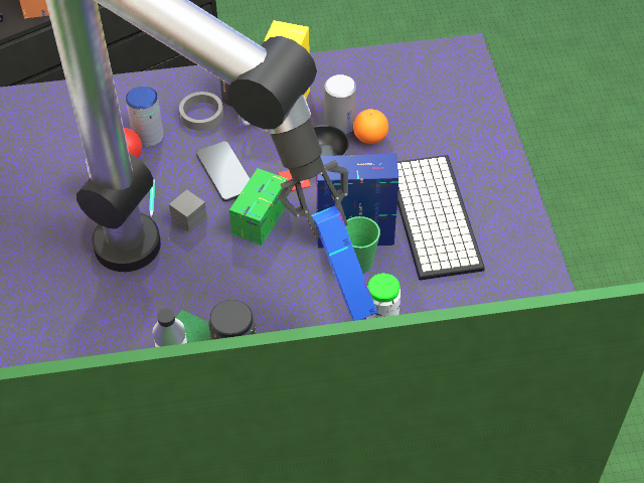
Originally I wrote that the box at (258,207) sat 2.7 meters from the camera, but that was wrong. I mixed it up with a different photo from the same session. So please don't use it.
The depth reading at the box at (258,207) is 2.3 meters.
